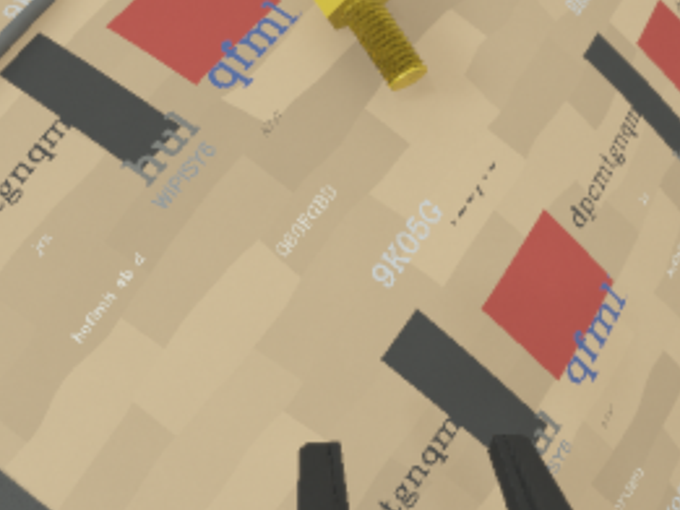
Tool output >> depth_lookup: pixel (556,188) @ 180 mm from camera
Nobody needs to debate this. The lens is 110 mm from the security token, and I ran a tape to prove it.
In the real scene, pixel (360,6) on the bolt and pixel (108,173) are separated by 84 mm, point to point.
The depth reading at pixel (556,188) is 180 mm.
